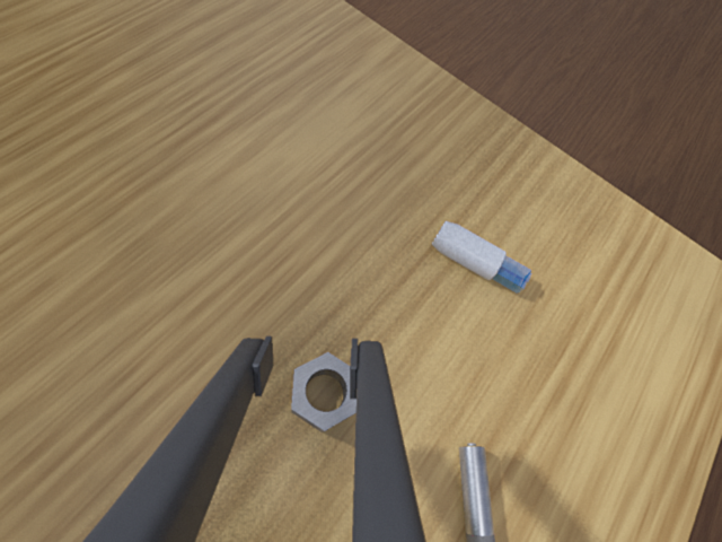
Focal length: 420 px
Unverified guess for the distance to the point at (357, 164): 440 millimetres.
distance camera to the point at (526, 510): 168 millimetres
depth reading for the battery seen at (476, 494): 158 millimetres
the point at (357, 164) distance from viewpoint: 226 millimetres
